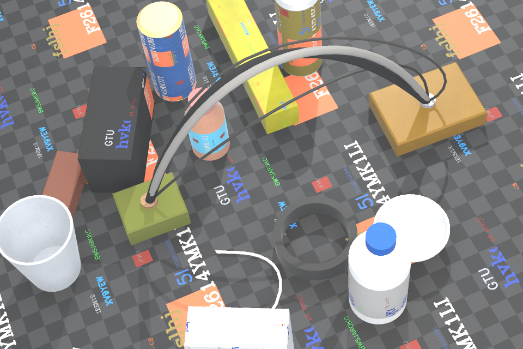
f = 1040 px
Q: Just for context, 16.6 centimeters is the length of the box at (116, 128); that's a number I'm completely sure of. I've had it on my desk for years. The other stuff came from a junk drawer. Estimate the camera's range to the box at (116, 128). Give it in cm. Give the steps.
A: Physical size ≈ 16.6 cm (given)
Edge pixels: (107, 192), (124, 67)
Size in pixels = √((124 - 107)² + (192 - 67)²) = 126 px
Depth = focal length × physical size / size in pixels = 1040 × 16.6 / 126 = 137.0 cm
